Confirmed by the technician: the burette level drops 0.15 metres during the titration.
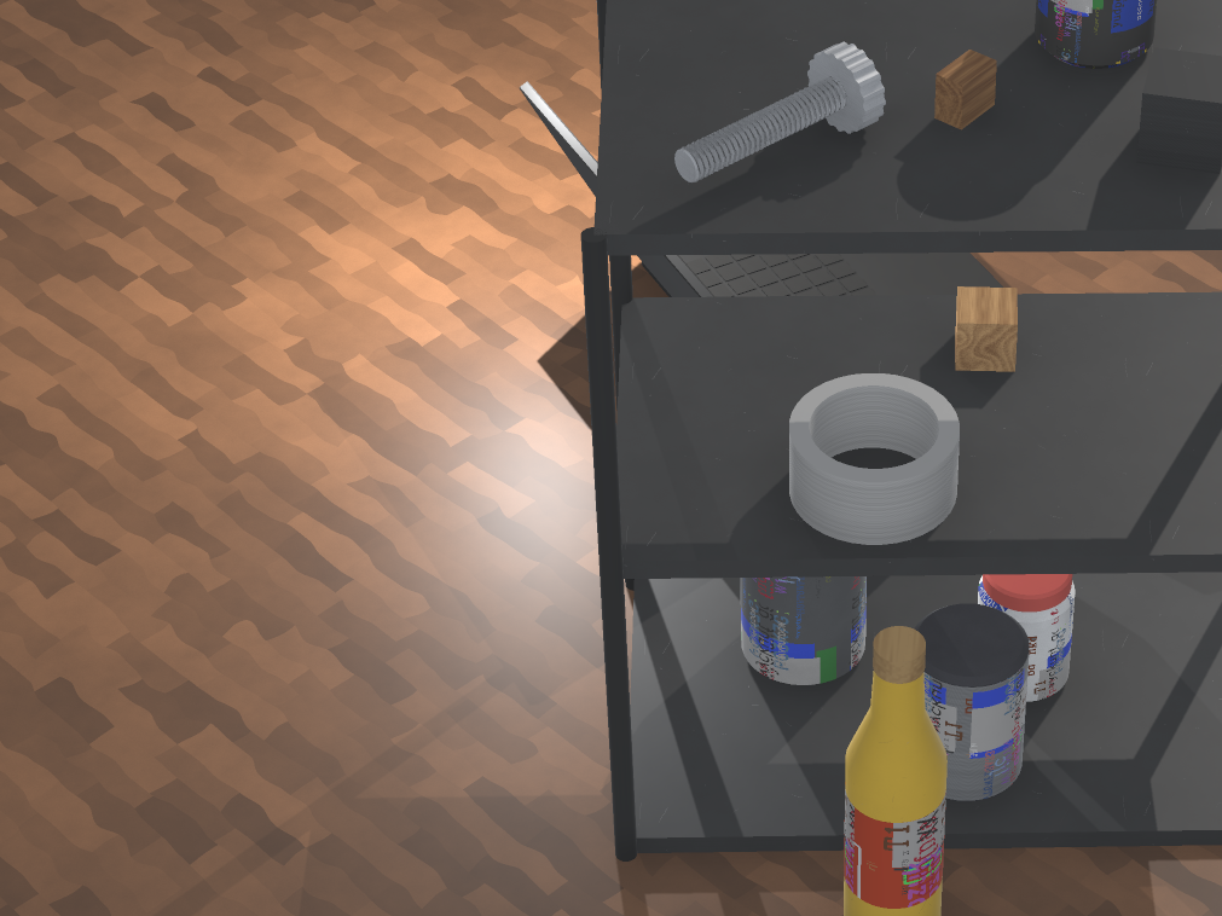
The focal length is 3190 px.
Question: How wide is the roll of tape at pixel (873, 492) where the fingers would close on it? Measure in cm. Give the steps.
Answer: Depth ≈ 184.5 cm
Edge pixels: (789, 459), (957, 459)
Span in pixels = 957 - 789 = 168 px
Real span = depth × span in pixels / focal length = 184.5 × 168 / 3190 = 9.7 cm
